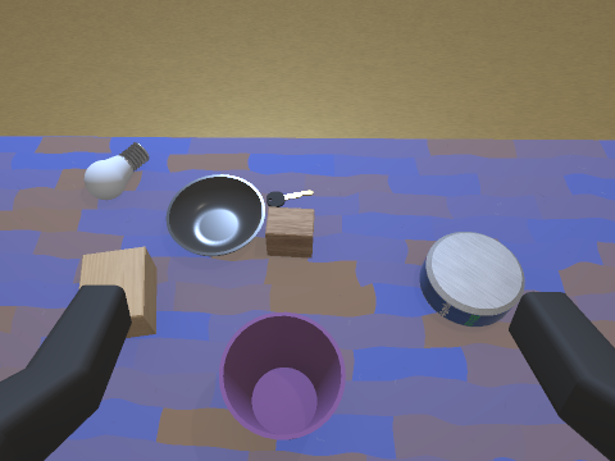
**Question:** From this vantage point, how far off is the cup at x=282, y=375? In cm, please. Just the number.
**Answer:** 39

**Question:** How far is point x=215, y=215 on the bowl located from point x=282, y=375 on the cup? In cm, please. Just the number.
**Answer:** 18.5

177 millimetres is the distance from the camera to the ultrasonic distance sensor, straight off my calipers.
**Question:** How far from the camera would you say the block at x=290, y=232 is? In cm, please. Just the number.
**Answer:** 42.6

